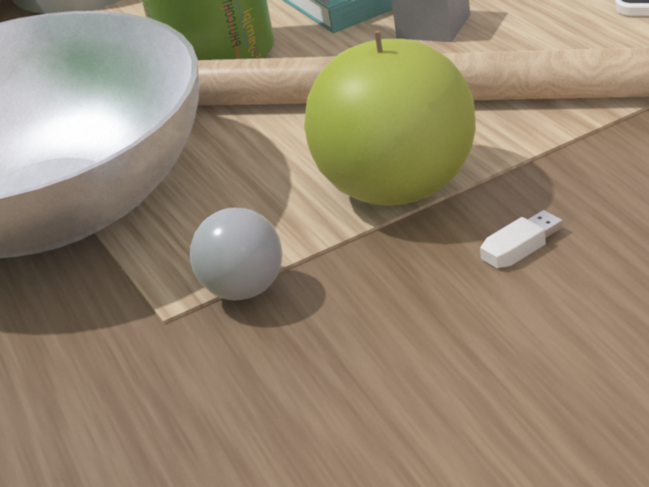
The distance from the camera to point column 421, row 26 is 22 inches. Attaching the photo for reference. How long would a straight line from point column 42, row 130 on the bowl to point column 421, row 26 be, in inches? 6
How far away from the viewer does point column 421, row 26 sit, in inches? 22
